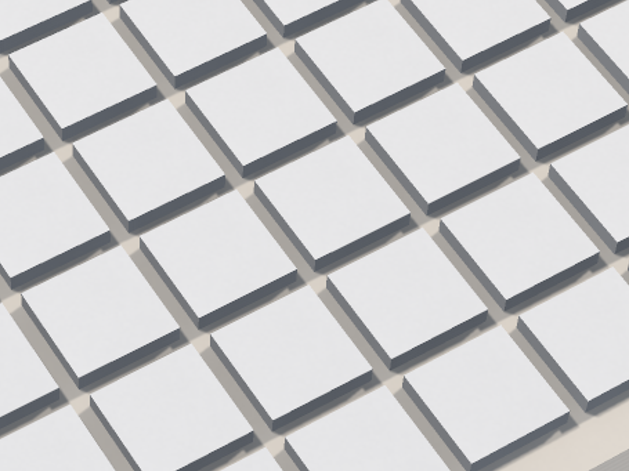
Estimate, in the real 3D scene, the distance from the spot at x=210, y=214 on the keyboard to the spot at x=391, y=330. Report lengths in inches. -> Approximately 1.2 inches.
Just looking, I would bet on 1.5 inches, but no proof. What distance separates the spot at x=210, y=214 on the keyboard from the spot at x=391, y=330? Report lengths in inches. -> Straight line: 1.2 inches.
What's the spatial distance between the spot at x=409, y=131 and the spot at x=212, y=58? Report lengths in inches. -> Close to 1.2 inches.
